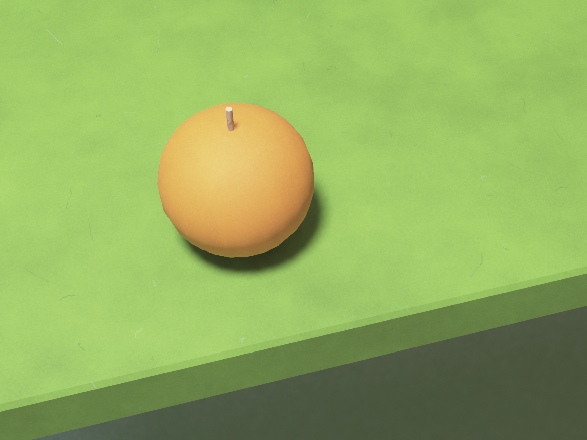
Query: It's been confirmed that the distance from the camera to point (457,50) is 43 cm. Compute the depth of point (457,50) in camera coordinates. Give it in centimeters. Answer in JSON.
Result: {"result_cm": 43}
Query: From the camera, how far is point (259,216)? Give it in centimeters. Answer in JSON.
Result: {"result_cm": 31.7}
